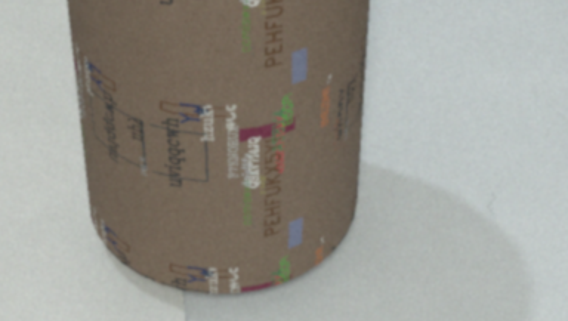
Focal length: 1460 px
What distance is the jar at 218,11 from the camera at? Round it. 30 centimeters.
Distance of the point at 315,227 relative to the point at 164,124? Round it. 5 centimeters.
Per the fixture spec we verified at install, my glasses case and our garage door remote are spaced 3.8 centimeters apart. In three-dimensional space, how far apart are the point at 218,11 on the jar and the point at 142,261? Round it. 8 centimeters.
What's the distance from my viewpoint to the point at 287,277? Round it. 36 centimeters.
